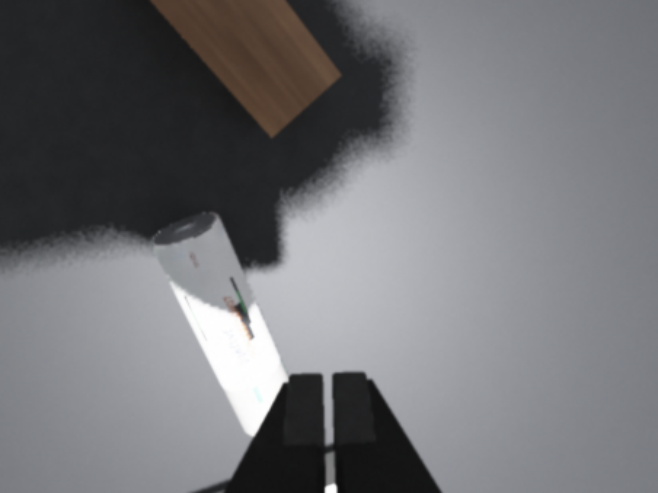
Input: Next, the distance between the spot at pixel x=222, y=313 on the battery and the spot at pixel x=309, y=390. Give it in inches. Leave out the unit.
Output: 1.7
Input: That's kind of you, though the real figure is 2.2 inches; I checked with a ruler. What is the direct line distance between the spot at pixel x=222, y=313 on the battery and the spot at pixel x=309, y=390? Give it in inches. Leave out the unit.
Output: 2.2
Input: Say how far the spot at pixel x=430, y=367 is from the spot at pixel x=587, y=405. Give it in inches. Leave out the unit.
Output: 4
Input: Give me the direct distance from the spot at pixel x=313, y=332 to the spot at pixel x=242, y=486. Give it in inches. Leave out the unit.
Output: 4.6
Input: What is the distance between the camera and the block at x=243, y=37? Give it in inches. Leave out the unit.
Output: 6
